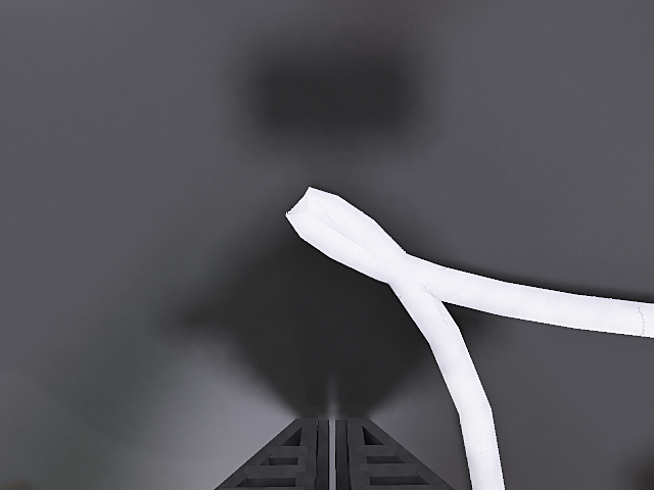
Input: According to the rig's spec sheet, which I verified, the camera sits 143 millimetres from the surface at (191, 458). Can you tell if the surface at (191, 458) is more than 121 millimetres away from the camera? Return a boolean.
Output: true
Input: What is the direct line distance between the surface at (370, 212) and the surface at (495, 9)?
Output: The segment joining the surface at (370, 212) and the surface at (495, 9) has a length of 50 millimetres.
